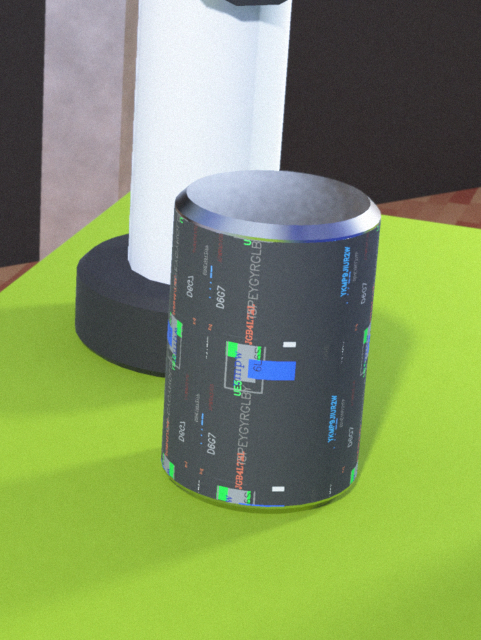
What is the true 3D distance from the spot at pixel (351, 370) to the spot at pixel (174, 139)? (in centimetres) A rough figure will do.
16 cm
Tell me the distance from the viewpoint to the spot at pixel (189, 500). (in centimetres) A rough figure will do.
67 cm
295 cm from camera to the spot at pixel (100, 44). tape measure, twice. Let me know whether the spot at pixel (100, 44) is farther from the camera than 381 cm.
no
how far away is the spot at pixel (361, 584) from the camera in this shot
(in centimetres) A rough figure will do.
62 cm
